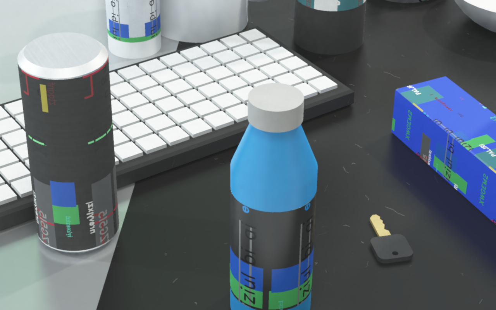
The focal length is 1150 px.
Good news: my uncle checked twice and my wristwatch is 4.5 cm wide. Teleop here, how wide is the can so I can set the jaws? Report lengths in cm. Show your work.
Depth ≈ 69.6 cm
Opposite edges: (27, 145), (113, 139)
Apparent span = √((113 - 27)² + (145 - 139)²) = 86 px
Physical span = depth · apparent span / focal length = 69.6 · 86 / 1150 = 5.2 cm
